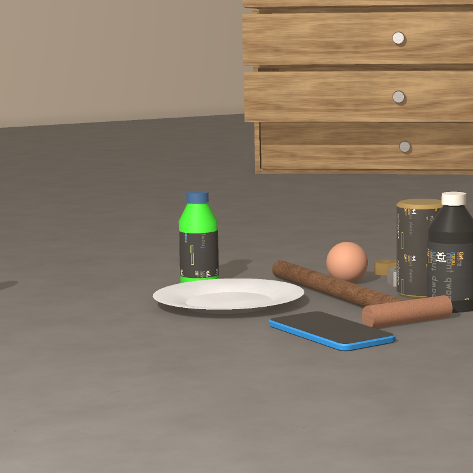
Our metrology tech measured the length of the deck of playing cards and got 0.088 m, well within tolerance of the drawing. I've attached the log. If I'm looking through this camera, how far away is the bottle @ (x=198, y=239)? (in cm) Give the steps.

Physical span: about 11.9 cm
Edge pixels: (197, 191), (199, 279)
Span in the image = sqrt((199 - 197)^2 + (279 - 191)^2) = 88 px
Focal length: about 1260 px
Depth = focal length * physical span / span in the image = 1260 * 11.9 / 88 = 170.4 cm
